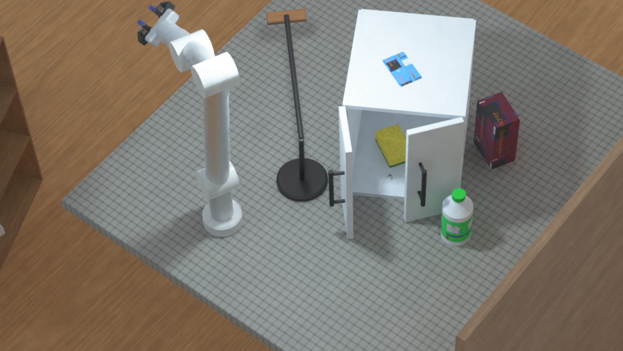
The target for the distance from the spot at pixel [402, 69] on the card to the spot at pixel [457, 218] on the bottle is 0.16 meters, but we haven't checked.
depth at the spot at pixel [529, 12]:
5.12 meters
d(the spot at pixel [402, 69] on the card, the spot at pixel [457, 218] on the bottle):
0.35 meters
